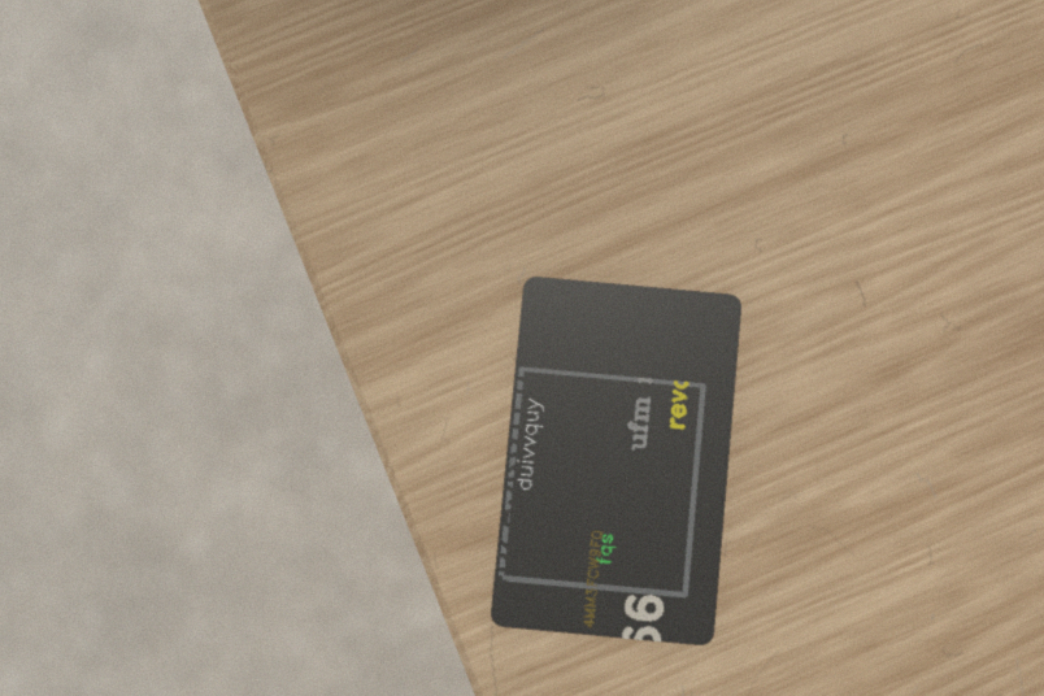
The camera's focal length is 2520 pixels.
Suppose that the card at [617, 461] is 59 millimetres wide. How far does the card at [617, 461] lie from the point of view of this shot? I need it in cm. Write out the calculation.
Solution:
Real span = 5.9 cm (as stated)
Opposite edges: (506, 450), (728, 470)
Apparent span = sqrt((728 - 506)**2 + (470 - 450)**2) = 223 px
Depth = focal length * real span / apparent span = 2520 * 5.9 / 223 = 66.7 cm
